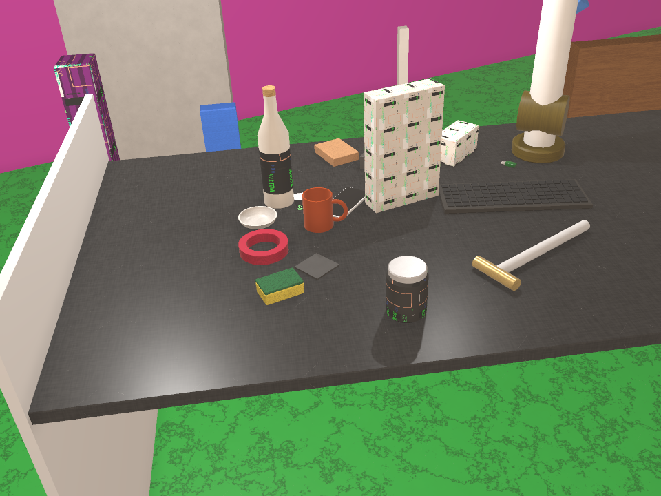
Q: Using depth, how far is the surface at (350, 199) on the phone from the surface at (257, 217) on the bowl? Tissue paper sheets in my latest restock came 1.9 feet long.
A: roughly 0.8 feet
